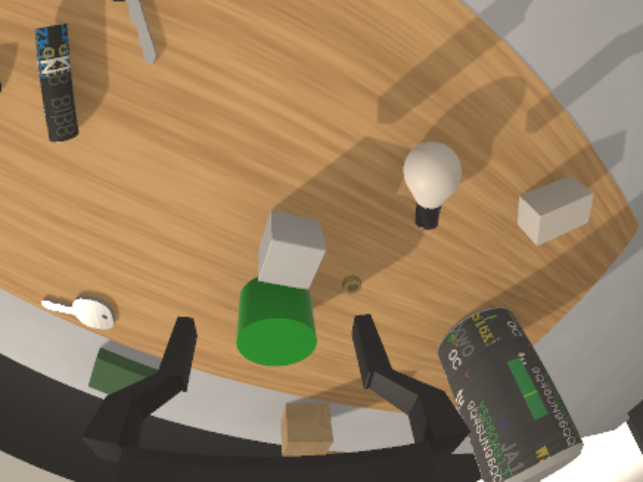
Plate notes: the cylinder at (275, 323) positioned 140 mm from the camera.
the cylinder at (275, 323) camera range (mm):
140
